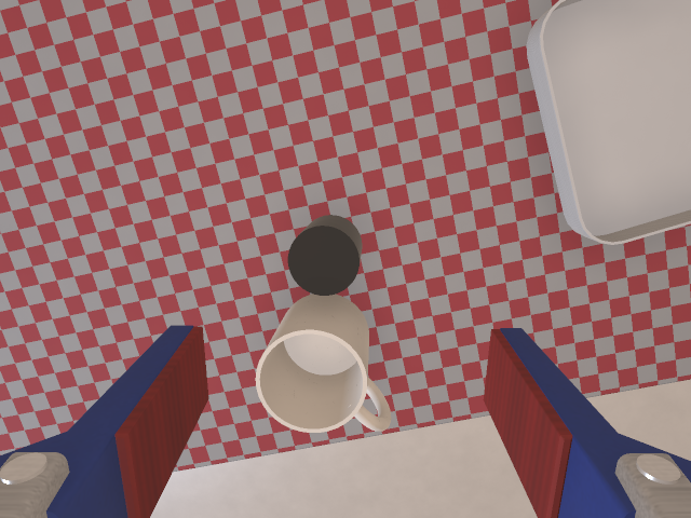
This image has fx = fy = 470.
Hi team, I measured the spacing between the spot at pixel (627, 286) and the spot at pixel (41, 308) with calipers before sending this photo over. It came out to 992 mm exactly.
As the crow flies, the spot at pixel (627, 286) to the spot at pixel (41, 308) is 992 mm.
